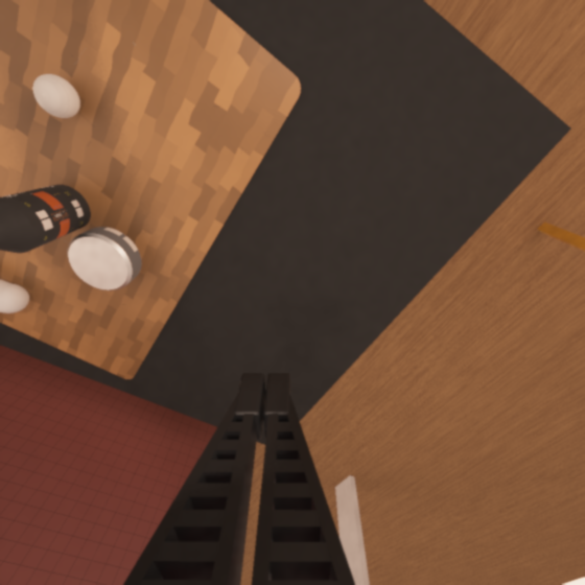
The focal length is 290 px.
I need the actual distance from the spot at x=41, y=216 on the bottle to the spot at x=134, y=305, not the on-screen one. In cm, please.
Approximately 17.9 cm.

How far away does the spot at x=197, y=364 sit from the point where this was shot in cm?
Approximately 52 cm.

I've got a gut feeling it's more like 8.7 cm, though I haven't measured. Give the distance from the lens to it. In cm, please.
Approximately 52 cm.

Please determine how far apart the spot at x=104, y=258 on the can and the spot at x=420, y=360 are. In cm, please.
Approximately 153.4 cm.

